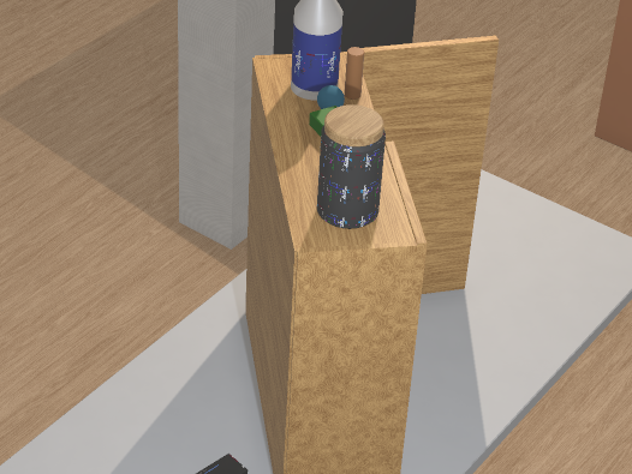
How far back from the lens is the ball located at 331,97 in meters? In camera coordinates, the ball located at 331,97 has a depth of 2.27 metres.
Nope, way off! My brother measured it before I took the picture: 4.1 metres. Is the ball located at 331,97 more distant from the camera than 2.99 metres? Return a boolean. true
